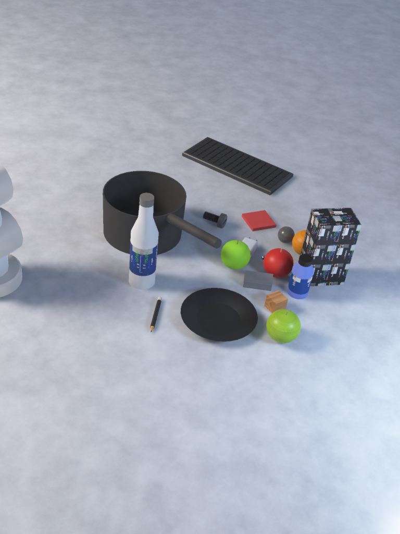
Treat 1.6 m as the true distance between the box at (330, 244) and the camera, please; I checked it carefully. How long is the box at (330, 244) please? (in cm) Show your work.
Distance from the camera: about 160.0 cm (as stated)
Edge pixels: (319, 285), (338, 208)
Span in pixels = sqrt((338 - 319)^2 + (285 - 208)^2) = 79 px
Focal length: about 700 px
True span = distance from the camera * span in pixels / focal length = 160.0 * 79 / 700 = 18.1 cm
